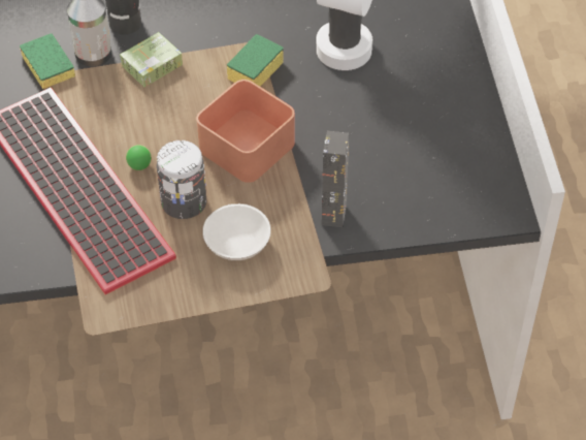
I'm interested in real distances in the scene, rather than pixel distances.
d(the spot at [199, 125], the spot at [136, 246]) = 0.8 ft
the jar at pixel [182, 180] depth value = 7.5 ft
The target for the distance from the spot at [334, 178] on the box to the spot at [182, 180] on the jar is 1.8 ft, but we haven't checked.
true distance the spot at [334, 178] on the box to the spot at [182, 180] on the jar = 0.8 ft
